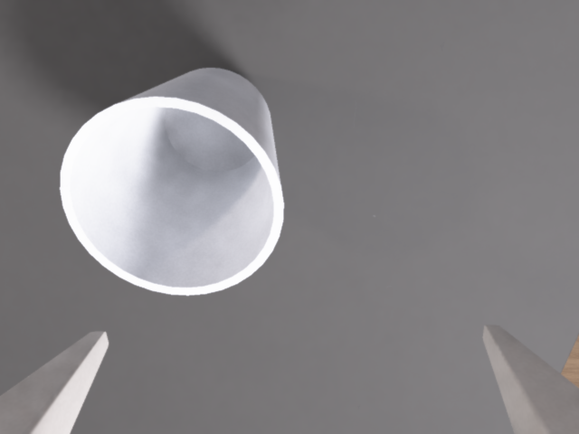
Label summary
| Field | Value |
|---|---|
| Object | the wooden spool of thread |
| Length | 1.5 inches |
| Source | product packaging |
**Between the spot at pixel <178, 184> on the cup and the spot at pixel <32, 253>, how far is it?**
4.1 inches

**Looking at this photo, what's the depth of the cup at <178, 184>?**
9.5 inches

